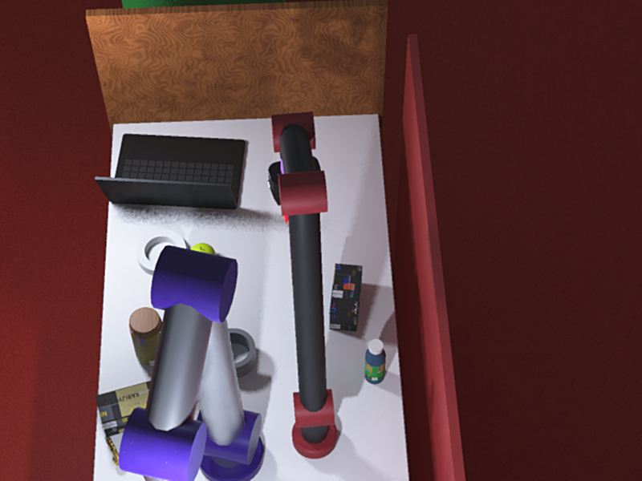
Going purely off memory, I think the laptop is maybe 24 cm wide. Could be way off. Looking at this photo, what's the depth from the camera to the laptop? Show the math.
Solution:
True span: about 30.1 cm
Edge pixels: (116, 168), (241, 174)
Span in pixels = sqrt((241 - 116)^2 + (174 - 168)^2) = 125 px
Focal length: about 1360 px
Depth = focal length * true span / span in pixels = 1360 * 30.1 / 125 = 327.5 cm
